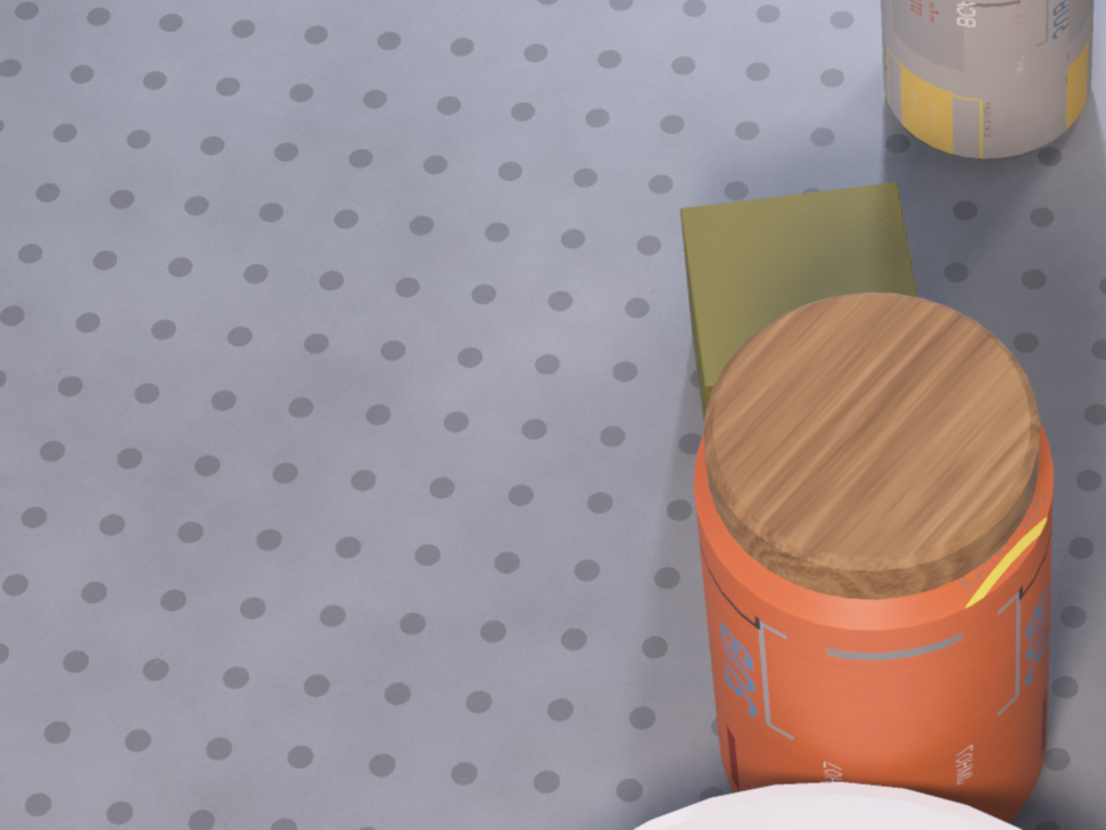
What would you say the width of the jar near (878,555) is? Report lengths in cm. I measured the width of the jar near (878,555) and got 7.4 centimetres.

7.4cm wide.

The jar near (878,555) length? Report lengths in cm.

10.9cm end to end.

